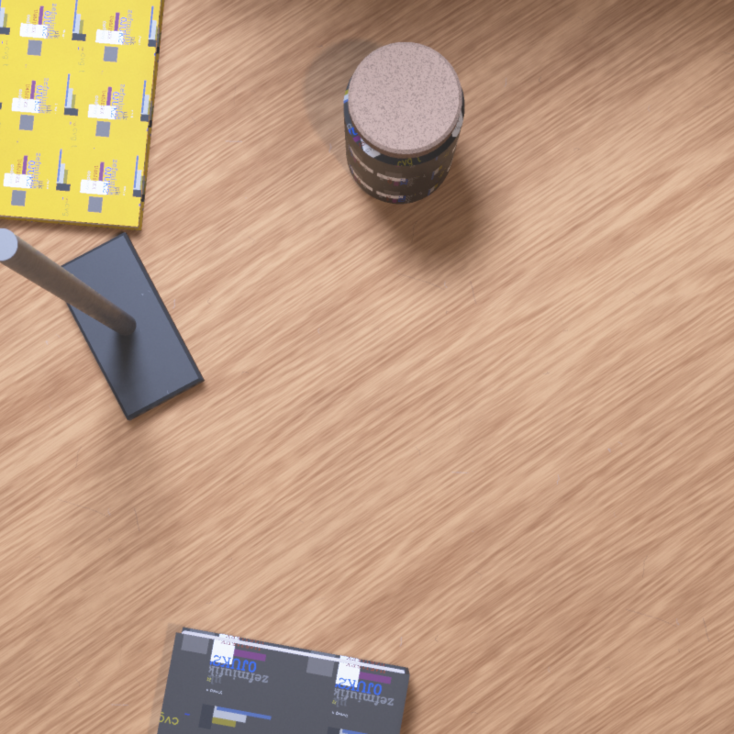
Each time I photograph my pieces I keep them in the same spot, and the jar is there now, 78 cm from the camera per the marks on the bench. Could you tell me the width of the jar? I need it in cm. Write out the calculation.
Distance = 78.0 cm, as given
Opposite edges: (344, 122), (461, 122)
Apparent size = 461 - 344 = 117 px
Focal length ≈ 1370 px
True size = distance × apparent size / focal length = 78.0 × 117 / 1370 = 6.7 cm
